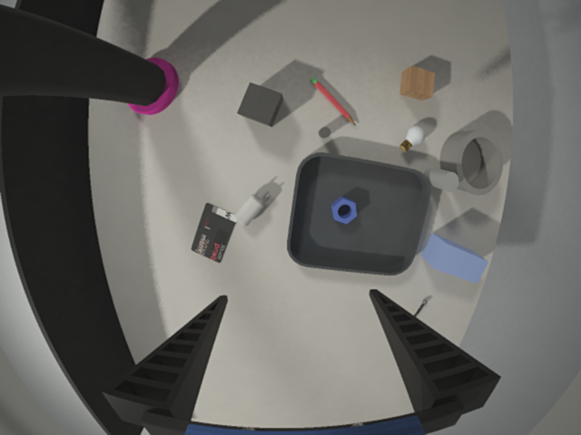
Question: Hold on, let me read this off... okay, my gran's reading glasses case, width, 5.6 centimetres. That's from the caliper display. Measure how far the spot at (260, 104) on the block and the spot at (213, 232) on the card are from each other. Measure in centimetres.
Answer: 20.3

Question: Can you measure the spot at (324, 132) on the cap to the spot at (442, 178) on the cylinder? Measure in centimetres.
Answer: 16.8

